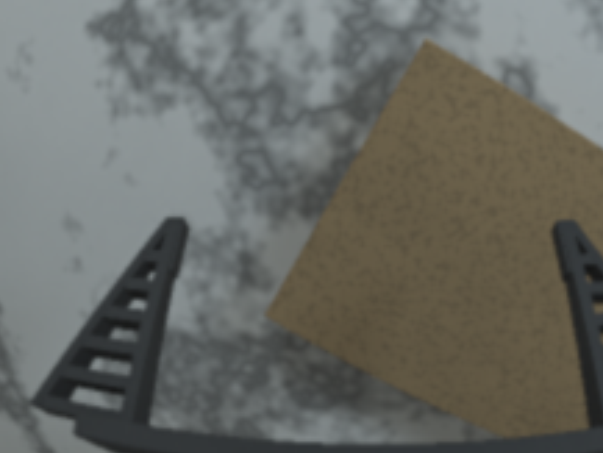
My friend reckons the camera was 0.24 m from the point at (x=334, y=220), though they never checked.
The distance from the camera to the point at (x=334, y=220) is 0.19 m.
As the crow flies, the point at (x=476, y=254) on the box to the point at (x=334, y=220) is 0.05 m.
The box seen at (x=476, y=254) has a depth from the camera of 0.18 m.
